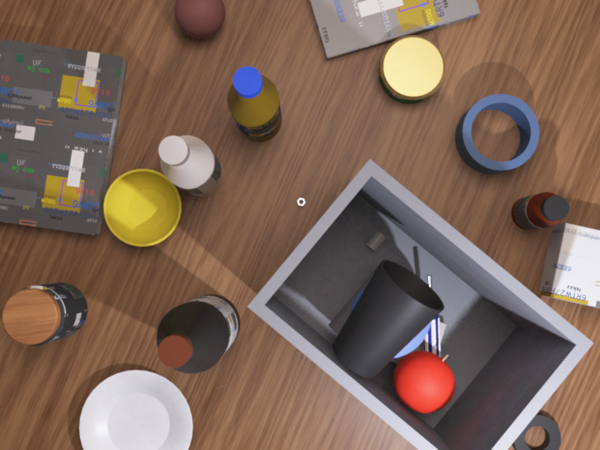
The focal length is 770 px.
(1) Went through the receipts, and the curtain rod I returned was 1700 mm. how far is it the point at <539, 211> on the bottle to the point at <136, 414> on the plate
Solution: 574 mm
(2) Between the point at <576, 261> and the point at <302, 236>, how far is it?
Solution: 349 mm
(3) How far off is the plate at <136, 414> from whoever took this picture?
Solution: 1005 mm
